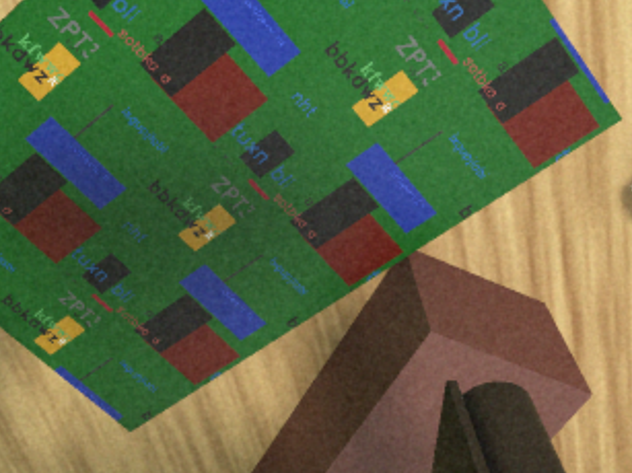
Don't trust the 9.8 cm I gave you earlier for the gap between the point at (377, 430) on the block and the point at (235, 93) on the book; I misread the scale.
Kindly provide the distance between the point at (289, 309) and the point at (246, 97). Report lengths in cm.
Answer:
about 7 cm
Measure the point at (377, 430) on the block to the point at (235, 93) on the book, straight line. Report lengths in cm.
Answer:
about 10.1 cm
